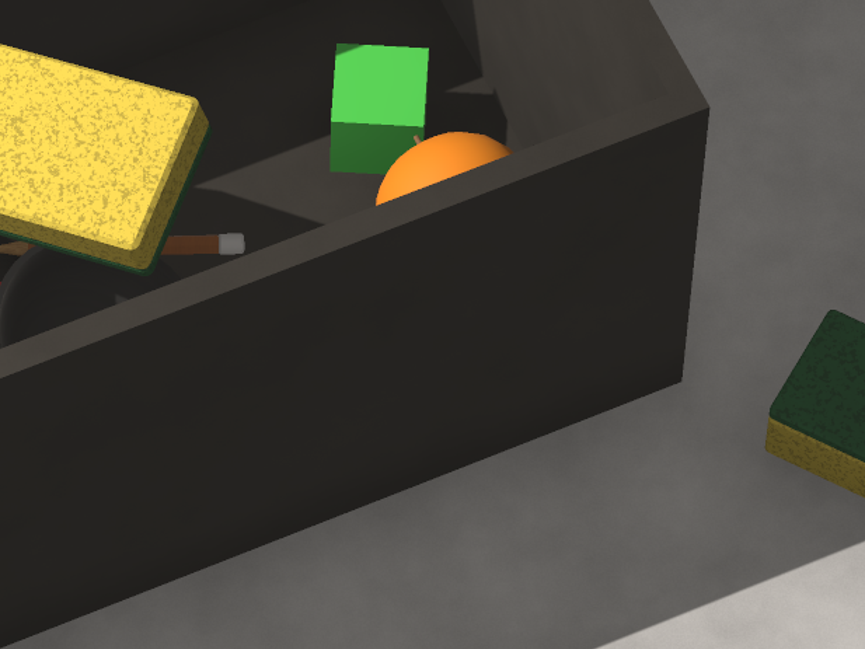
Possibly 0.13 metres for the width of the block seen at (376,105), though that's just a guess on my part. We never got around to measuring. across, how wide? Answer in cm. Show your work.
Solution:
Distance ≈ 307.4 cm
Opposite edges: (333, 107), (425, 112)
Size in the image = sqrt((425 - 333)^2 + (112 - 107)^2) = 92 px
Focal length ≈ 6990 px
Physical size = distance * size in the image / focal length = 307.4 * 92 / 6990 = 4.0 cm
